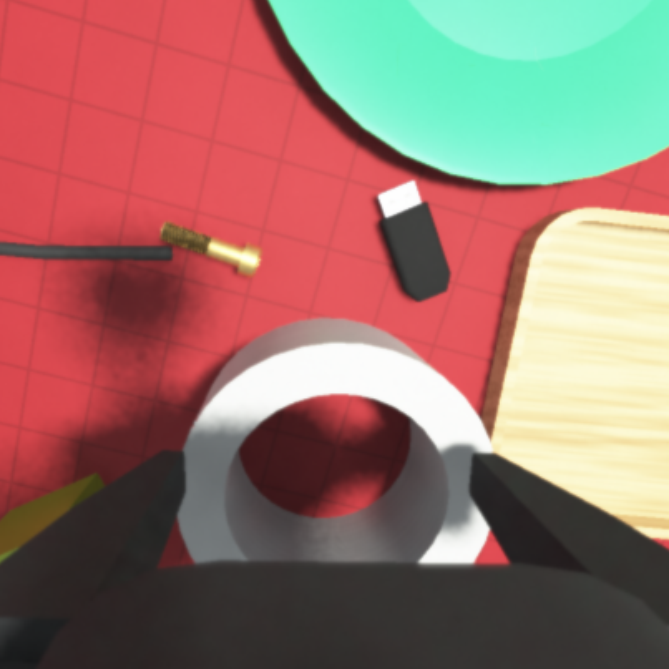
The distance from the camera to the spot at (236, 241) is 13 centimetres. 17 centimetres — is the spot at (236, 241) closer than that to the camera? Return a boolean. True
